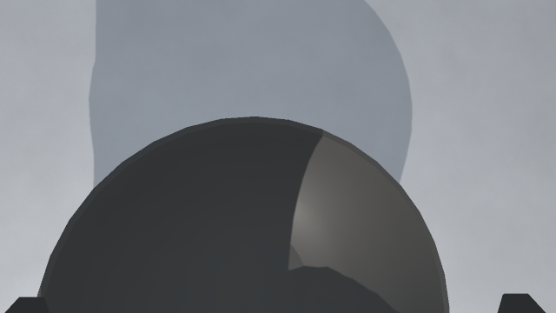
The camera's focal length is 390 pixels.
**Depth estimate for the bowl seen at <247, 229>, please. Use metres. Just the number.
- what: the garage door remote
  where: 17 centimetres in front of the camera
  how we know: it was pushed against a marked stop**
0.255

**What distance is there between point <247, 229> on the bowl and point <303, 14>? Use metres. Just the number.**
0.159

